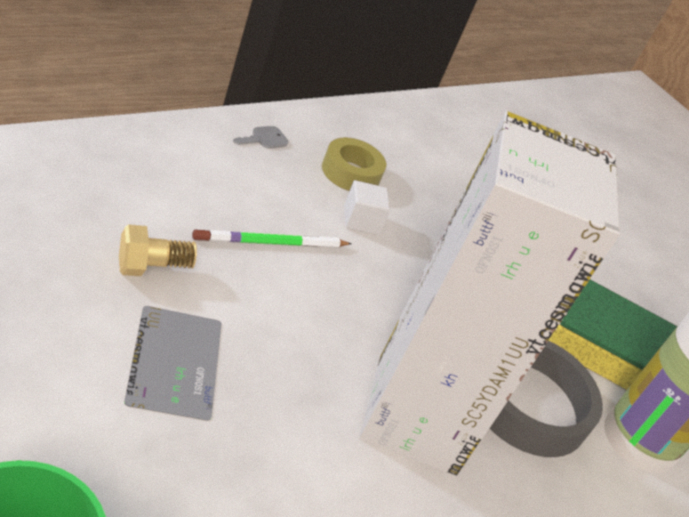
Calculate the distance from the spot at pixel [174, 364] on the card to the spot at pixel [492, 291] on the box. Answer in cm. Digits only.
21.6
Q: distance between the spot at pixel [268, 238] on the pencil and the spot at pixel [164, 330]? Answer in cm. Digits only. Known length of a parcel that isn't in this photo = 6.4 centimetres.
12.6
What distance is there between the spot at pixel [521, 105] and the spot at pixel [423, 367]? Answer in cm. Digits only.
53.8
